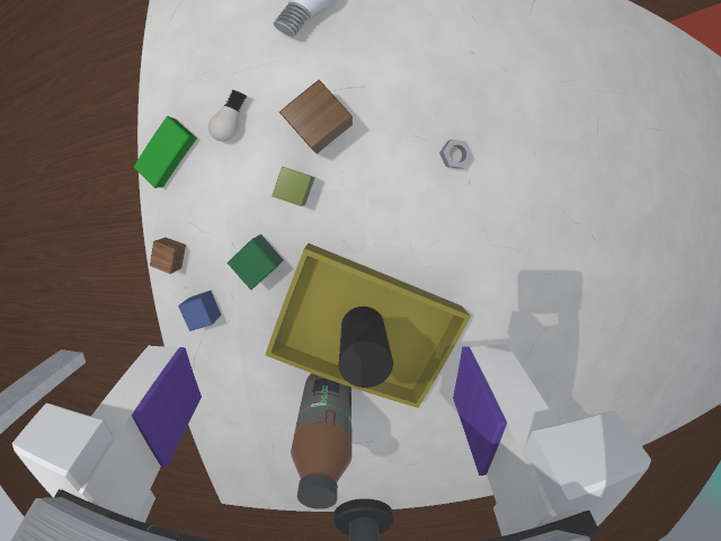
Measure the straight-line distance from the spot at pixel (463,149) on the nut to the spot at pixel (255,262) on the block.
21.8cm
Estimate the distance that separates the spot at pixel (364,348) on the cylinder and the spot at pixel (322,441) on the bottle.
8.3cm
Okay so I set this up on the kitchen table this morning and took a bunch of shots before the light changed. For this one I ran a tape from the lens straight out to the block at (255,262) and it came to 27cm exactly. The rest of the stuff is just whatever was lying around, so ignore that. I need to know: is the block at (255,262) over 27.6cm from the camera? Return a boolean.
false
